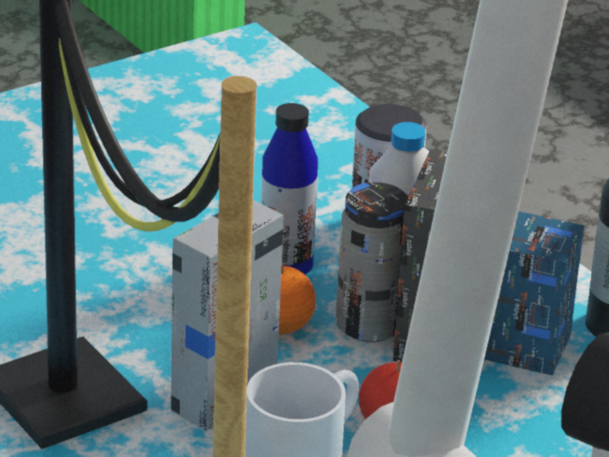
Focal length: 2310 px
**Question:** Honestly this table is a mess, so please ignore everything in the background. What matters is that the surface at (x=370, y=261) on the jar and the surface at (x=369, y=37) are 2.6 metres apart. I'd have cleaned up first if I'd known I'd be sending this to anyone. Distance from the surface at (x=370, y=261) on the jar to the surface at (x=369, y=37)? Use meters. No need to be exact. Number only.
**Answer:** 2.6

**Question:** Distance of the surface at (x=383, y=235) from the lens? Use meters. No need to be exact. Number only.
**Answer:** 2.5

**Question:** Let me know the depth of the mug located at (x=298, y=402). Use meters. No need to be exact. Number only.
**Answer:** 2.4

